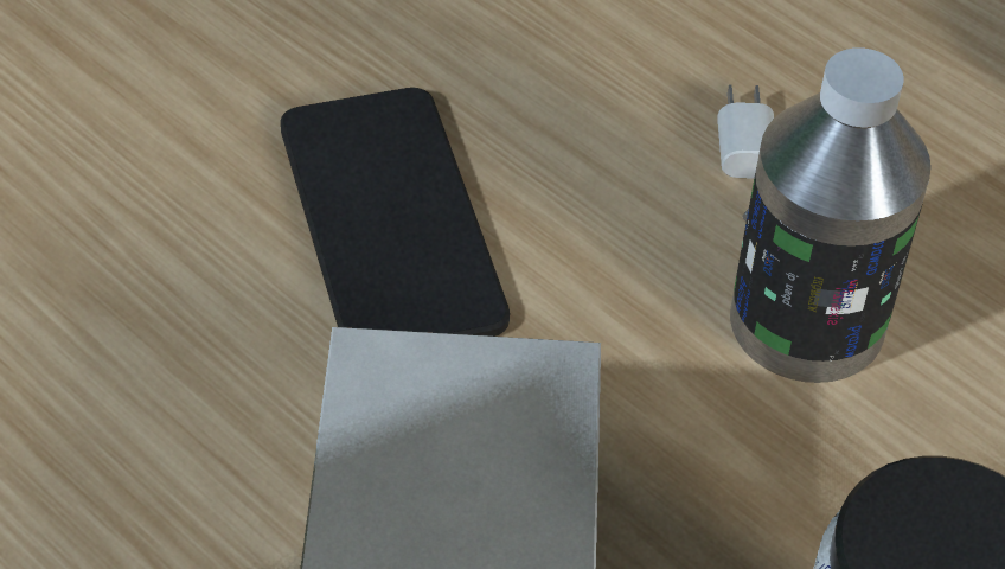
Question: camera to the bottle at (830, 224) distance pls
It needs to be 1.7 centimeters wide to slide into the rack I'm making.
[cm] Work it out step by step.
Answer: True span ≈ 6.6 cm
Opposite edges: (751, 194), (912, 234)
Span in pixels = √((912 − 751)² + (234 − 194)²) = 166 px
Focal length ≈ 2060 px
Depth = focal length × true span / span in pixels = 2060 × 6.6 / 166 = 81.9 cm
